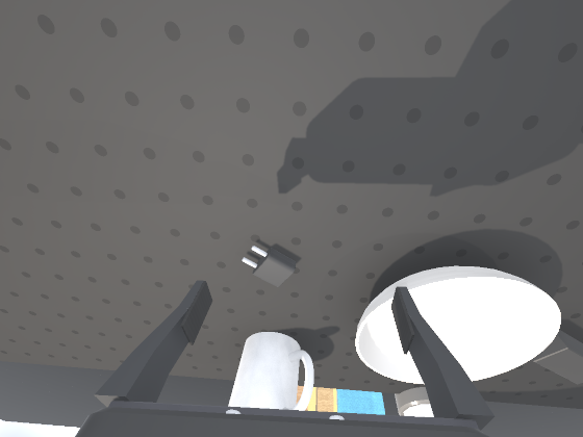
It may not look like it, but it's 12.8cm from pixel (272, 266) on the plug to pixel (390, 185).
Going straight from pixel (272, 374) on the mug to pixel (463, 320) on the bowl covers 22.6cm.
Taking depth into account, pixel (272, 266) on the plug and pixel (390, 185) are 12.8cm apart.
